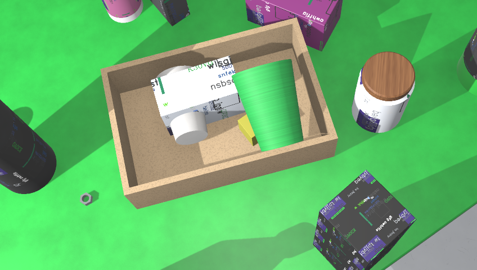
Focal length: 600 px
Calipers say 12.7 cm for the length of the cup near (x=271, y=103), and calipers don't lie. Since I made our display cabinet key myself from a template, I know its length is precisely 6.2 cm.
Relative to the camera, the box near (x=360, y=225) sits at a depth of 74.2 cm.
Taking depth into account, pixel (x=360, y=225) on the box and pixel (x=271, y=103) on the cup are 24.5 cm apart.
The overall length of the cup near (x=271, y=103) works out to 12.7 cm.
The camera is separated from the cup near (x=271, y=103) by 89.9 cm.
